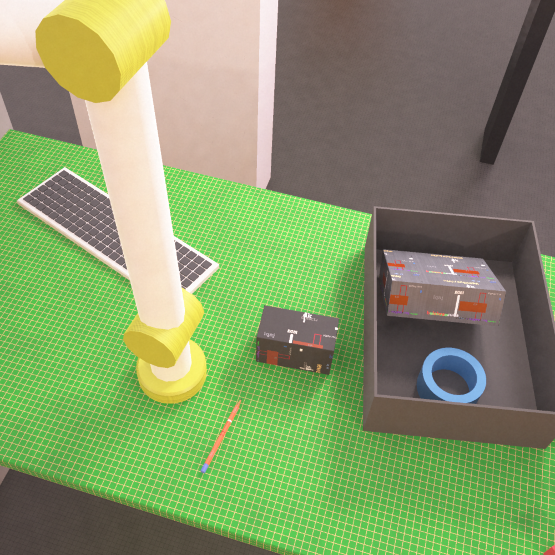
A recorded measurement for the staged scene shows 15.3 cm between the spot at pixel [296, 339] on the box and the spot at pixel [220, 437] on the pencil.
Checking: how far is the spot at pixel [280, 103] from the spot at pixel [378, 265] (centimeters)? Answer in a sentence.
The straight-line distance between the spot at pixel [280, 103] and the spot at pixel [378, 265] is 144.7 cm.
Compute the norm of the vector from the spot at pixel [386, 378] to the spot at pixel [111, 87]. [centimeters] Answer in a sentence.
Taking depth into account, the spot at pixel [386, 378] and the spot at pixel [111, 87] are 55.4 cm apart.
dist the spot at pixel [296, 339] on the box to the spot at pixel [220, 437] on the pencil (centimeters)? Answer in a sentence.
A straight line from the spot at pixel [296, 339] on the box to the spot at pixel [220, 437] on the pencil would be 15.3 cm long.
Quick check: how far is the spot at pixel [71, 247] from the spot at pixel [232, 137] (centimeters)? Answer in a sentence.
The vector from the spot at pixel [71, 247] to the spot at pixel [232, 137] has a length of 87.7 cm.
